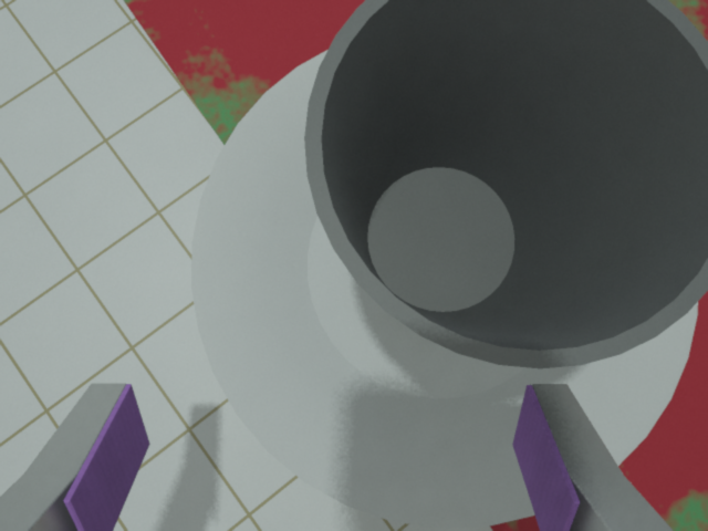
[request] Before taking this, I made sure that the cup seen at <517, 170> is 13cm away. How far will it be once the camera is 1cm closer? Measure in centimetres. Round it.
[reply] 12cm
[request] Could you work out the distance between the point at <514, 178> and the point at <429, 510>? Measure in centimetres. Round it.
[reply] Approximately 9cm
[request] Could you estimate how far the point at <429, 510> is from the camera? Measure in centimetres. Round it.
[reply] Approximately 12cm
